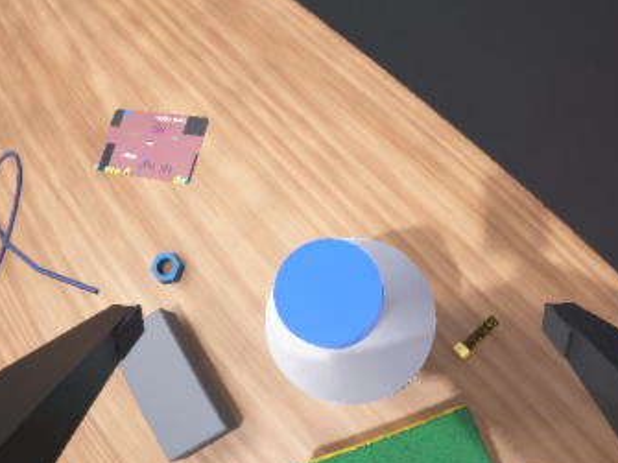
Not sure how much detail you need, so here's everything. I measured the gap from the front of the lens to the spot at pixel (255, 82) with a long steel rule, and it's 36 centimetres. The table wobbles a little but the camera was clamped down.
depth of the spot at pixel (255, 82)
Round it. 36 centimetres
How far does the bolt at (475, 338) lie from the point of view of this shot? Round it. 28 centimetres
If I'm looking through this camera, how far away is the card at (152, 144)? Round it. 36 centimetres
